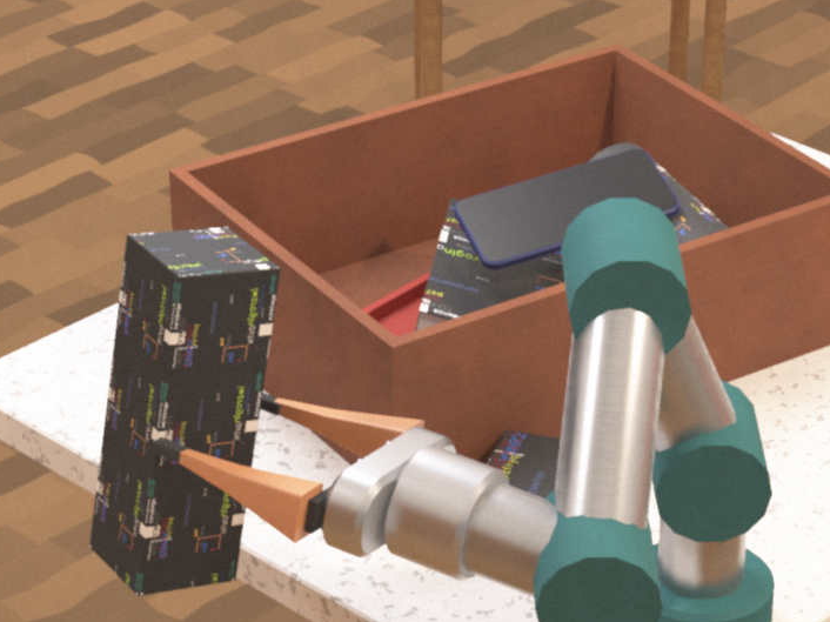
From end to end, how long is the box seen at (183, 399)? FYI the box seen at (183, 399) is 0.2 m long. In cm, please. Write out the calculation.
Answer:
Real size ≈ 20.0 cm, as given
No estimate is needed, so the answer is 20.0 cm.
